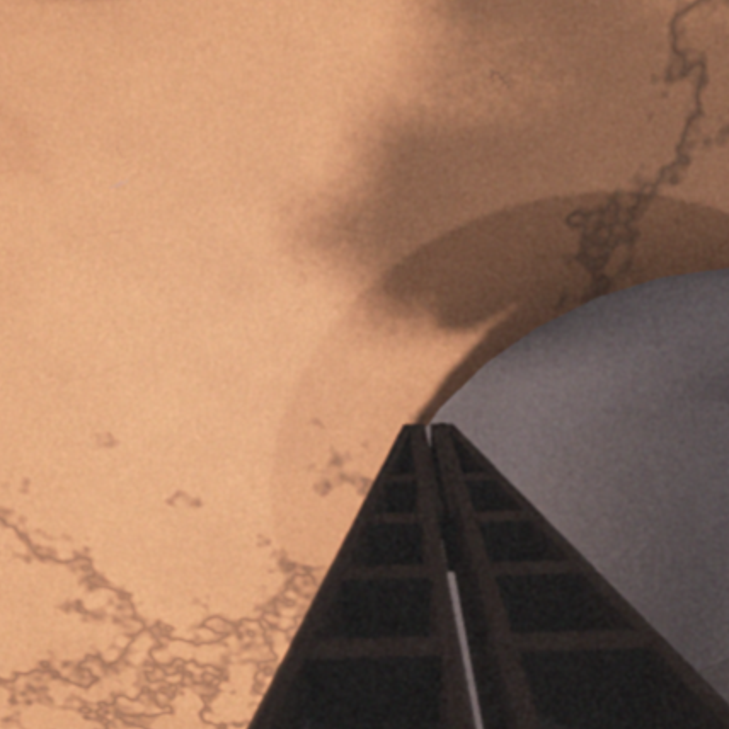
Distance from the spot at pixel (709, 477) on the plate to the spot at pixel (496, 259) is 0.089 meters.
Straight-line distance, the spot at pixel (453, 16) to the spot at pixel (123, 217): 0.089 meters.
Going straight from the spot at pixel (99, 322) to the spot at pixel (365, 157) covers 0.079 meters.
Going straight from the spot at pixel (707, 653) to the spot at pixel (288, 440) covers 0.151 meters.
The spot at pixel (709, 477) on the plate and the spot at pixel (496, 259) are 0.089 meters apart.
